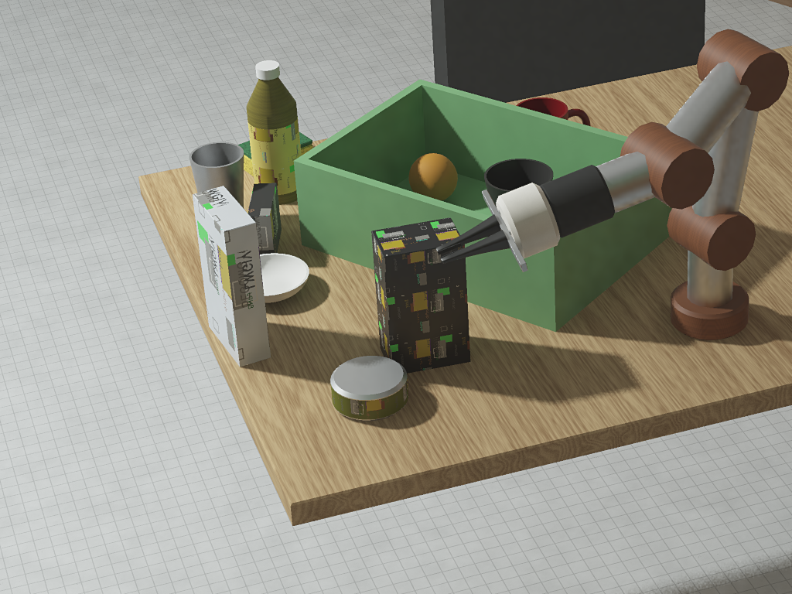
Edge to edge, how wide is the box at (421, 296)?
0.1 m
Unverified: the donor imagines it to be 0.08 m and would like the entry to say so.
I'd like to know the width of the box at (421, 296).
0.1 m
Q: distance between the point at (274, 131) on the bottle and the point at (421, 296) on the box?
0.44 m
